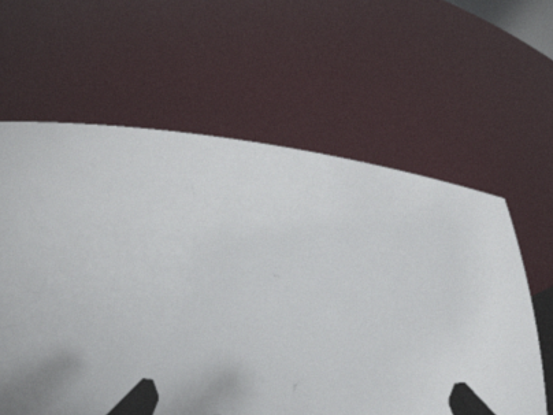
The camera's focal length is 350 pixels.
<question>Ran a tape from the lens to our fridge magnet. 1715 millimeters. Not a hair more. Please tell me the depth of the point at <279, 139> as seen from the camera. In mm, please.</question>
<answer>1543 millimeters</answer>
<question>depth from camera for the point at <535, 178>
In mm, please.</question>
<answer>1863 millimeters</answer>
